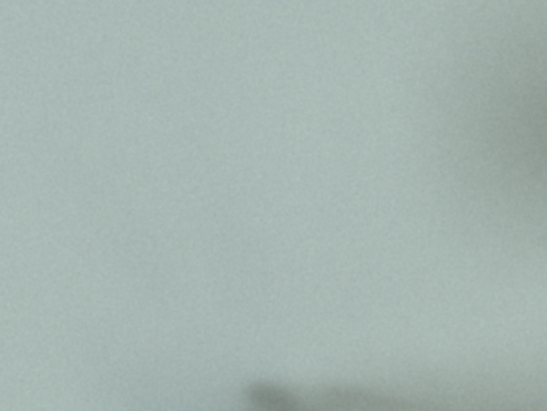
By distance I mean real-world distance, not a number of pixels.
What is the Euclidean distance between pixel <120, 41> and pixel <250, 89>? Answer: Just about 3 cm.
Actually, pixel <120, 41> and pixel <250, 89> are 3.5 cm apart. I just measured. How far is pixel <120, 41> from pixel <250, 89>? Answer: No need to estimate: it's 3.5 cm.
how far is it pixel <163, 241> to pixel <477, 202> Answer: 9 cm
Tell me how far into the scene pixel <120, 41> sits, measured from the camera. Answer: Depth: 13.7 cm.
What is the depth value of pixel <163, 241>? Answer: The depth is 15.1 cm.
